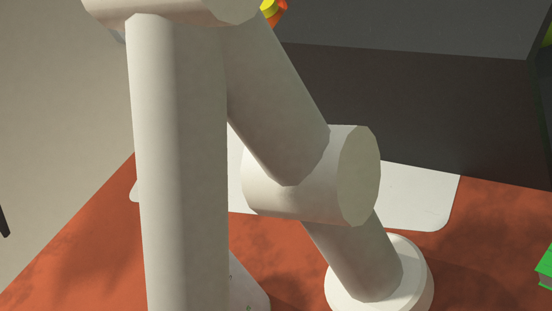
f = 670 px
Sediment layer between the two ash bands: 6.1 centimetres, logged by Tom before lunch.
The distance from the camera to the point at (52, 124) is 253.7 centimetres.
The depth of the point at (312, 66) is 66.1 centimetres.
